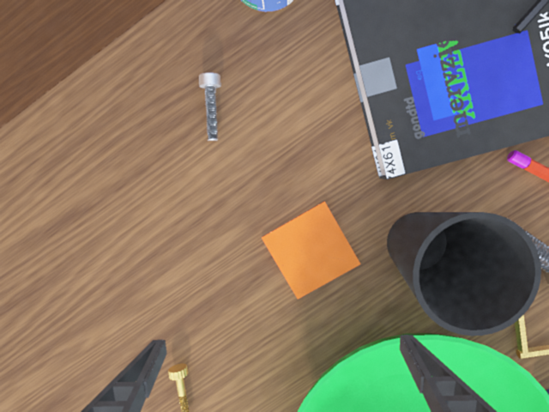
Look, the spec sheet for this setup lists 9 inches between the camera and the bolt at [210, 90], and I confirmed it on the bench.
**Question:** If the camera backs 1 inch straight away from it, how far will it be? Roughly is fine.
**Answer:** 10 inches

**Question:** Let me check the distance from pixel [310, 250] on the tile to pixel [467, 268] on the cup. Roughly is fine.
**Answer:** Around 3 inches

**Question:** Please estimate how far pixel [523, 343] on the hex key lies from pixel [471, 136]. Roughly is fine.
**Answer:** Around 5 inches

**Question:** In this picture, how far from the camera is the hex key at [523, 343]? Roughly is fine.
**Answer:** Around 9 inches

